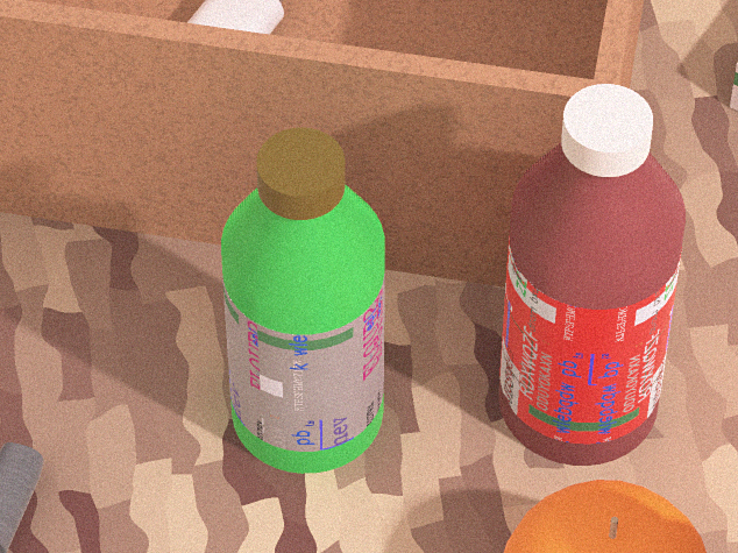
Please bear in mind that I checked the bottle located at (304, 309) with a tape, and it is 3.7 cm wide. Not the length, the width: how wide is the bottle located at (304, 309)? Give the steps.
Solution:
Physical size = 3.7 cm, as given
No estimate is needed, so the answer is 3.7 cm.
